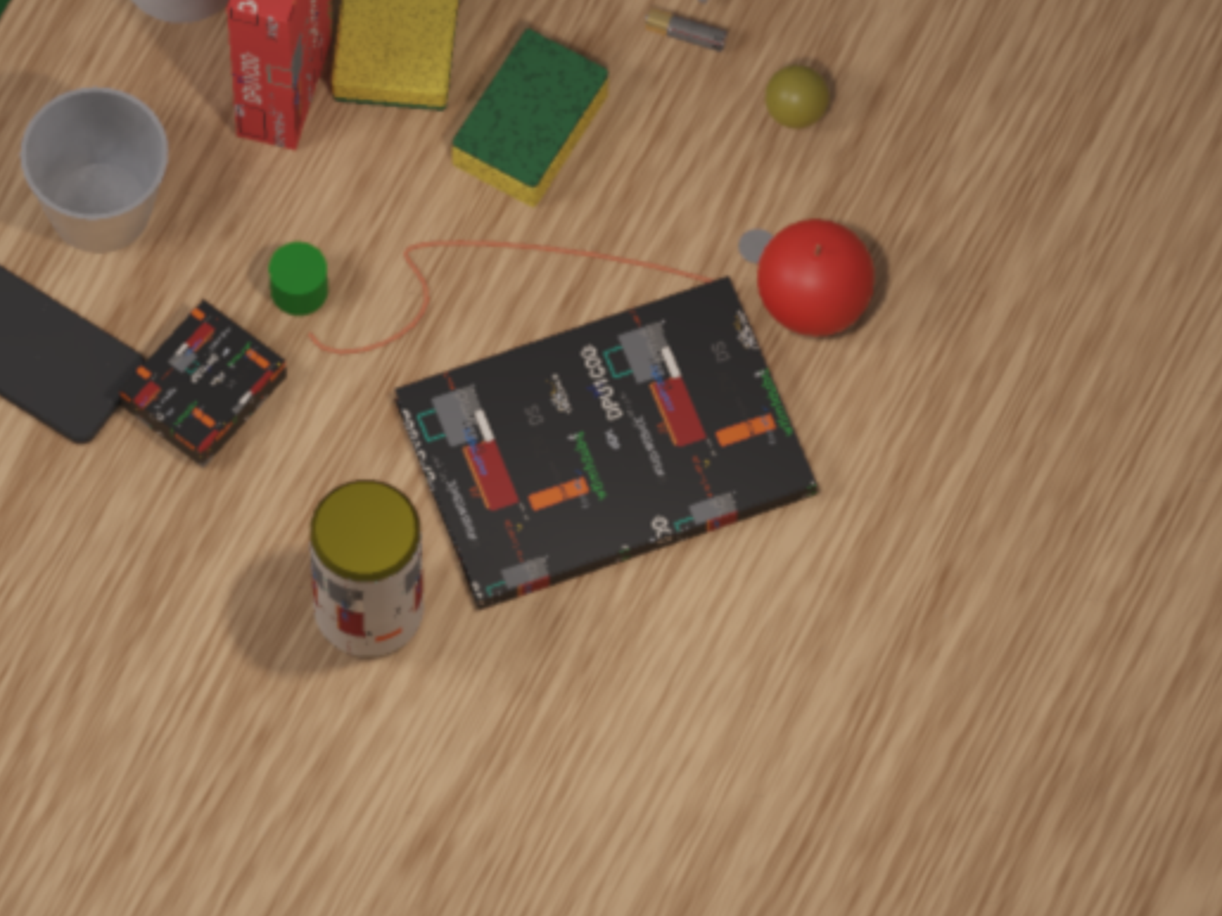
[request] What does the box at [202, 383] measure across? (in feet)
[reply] approx. 0.3 feet
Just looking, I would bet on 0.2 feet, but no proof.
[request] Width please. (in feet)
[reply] approx. 0.3 feet
